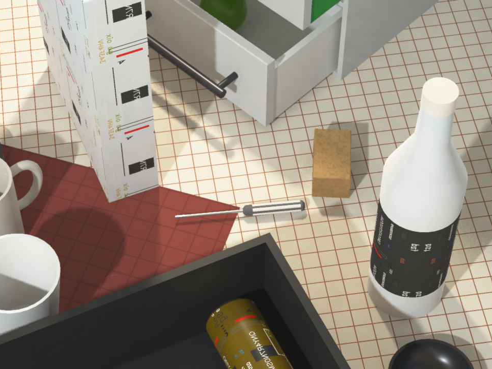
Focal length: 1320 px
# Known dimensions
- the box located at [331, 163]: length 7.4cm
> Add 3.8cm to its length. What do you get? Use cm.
11.2
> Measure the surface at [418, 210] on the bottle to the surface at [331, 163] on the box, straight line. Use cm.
23.3
